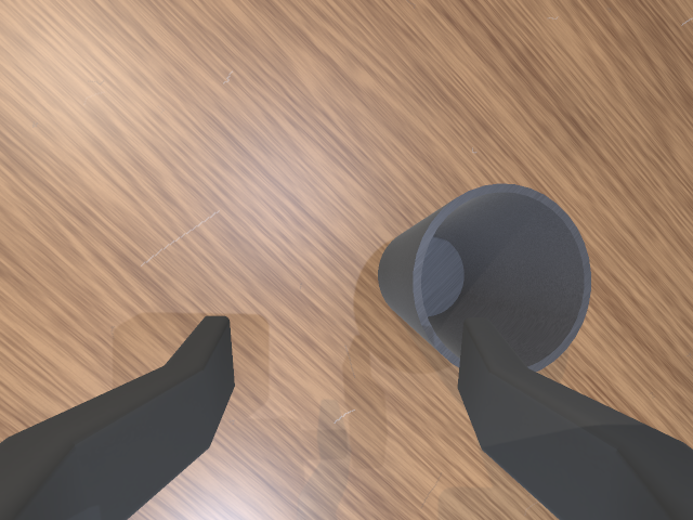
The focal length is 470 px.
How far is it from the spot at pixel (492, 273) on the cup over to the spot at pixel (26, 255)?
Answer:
The distance is about 20.9 centimeters.
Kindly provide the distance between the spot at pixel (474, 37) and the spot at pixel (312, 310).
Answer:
It comes to 16.7 centimeters.
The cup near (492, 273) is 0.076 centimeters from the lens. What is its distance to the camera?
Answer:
About 22.3 centimeters, going by the photo. Is 0.076 centimeters a typo?
